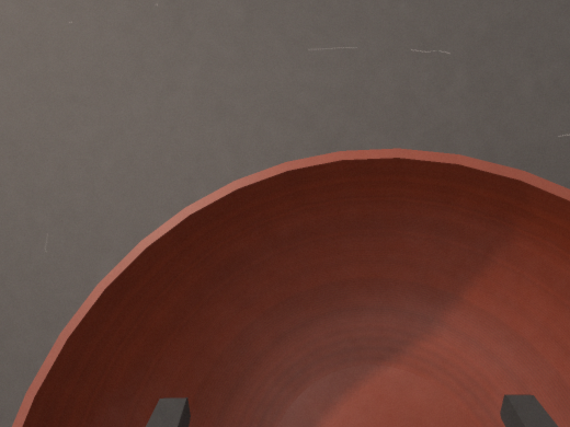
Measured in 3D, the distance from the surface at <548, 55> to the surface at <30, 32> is 11.5 inches.
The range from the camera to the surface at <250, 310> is 6 inches.
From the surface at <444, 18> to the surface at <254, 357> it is 7 inches.
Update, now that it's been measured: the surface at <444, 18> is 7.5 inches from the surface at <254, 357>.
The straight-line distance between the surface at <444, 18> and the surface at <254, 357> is 7.5 inches.
